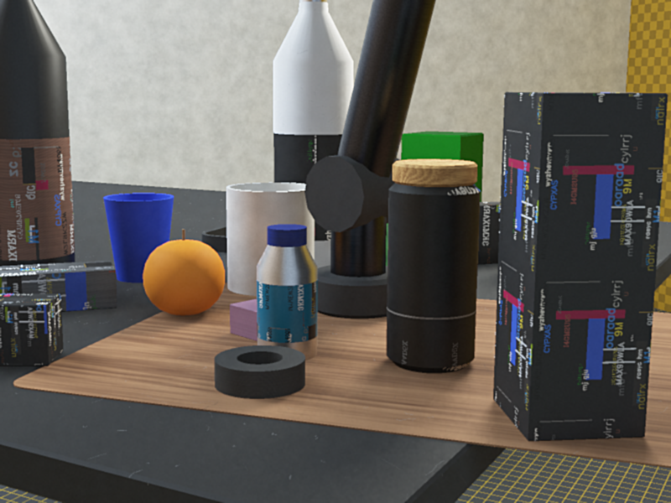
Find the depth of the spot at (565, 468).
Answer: 2.637 meters
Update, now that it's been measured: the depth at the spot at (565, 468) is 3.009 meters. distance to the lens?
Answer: 3.009 meters
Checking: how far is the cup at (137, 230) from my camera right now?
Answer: 1.096 meters
